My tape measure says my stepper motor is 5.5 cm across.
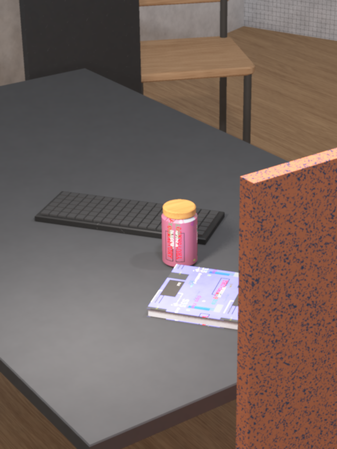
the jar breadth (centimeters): 6
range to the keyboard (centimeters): 207
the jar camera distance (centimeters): 186
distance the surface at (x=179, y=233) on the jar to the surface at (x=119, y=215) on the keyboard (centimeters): 24
